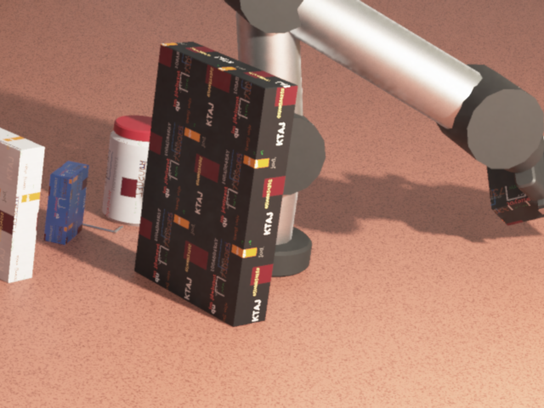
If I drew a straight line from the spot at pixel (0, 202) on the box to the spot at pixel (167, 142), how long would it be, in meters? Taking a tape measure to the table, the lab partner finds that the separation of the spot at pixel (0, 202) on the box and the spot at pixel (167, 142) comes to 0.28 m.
0.28 m.
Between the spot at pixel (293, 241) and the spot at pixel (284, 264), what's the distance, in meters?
Approx. 0.07 m.
